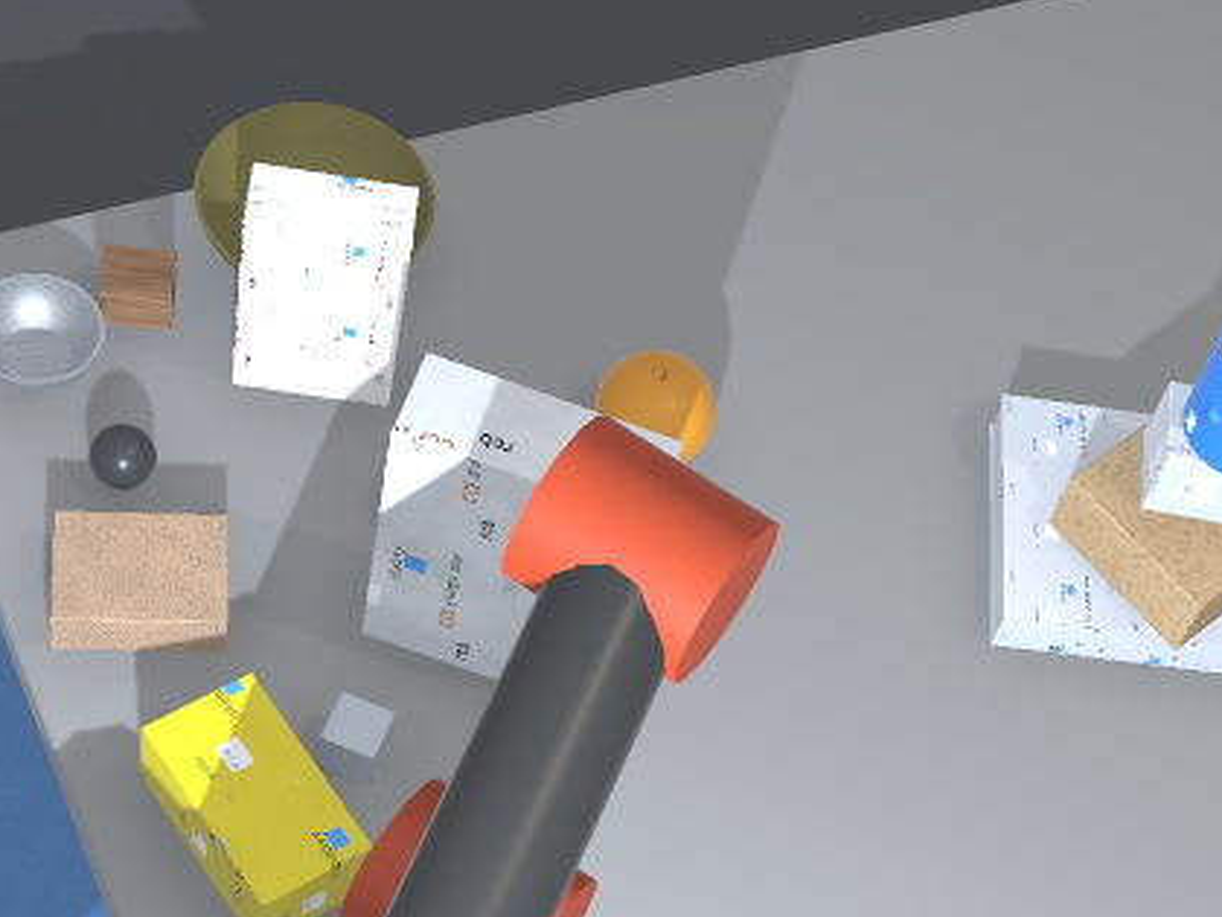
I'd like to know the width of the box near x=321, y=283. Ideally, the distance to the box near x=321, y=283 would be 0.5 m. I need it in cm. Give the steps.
Distance ≈ 182.2 cm
Opposite edges: (242, 273), (403, 296)
Size in the image = √((403 − 242)² + (296 − 273)²) = 163 px
Focal length ≈ 3110 px
Real size = distance × size in the image ÷ focal length = 182.2 × 163 ÷ 3110 = 9.5 cm
